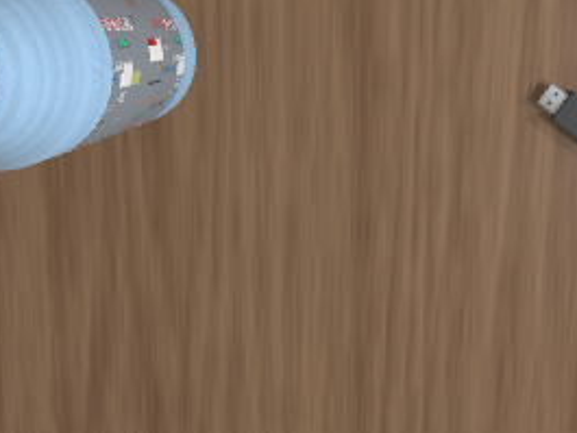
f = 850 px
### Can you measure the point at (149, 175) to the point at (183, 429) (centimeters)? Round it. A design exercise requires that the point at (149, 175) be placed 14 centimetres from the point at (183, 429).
9 centimetres

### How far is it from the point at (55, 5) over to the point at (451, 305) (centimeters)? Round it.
17 centimetres

